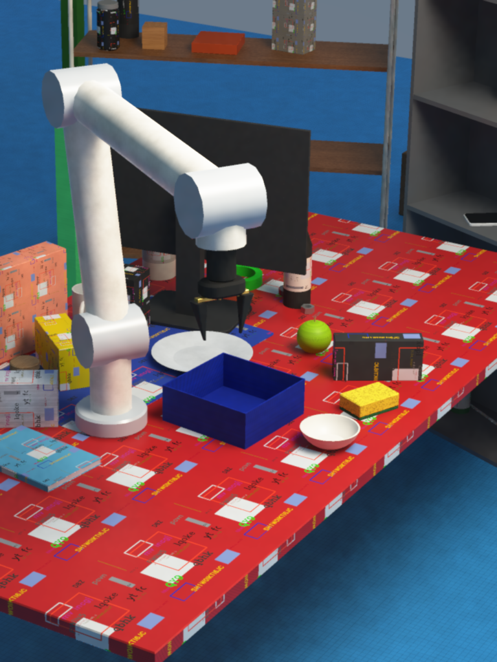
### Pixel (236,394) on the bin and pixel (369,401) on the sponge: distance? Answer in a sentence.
Going straight from pixel (236,394) on the bin to pixel (369,401) on the sponge covers 0.27 m.

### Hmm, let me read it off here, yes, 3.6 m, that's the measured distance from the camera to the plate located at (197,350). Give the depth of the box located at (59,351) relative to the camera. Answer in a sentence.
Seen from the camera, the box located at (59,351) lies at a depth of 3.39 m.

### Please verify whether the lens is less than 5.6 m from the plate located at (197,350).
yep

